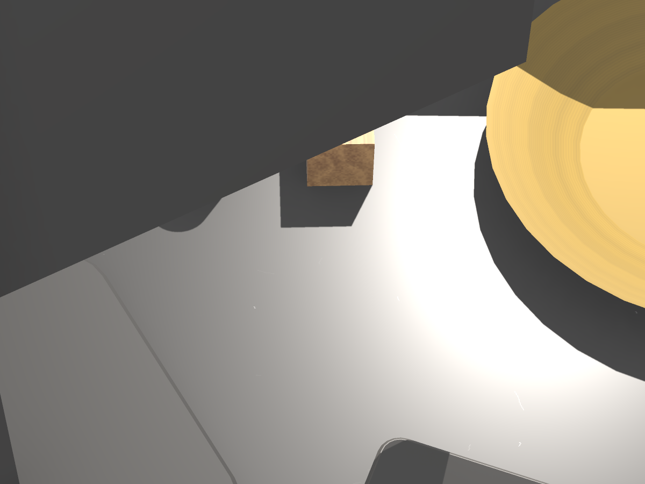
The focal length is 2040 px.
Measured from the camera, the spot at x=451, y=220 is 94.5 centimeters away.
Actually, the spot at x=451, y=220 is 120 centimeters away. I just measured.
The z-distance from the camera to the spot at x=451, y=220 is 120 centimeters.
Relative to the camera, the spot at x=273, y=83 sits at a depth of 97 centimeters.
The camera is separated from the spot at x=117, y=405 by 110.7 centimeters.
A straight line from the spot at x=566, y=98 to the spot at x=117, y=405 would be 34.2 centimeters long.
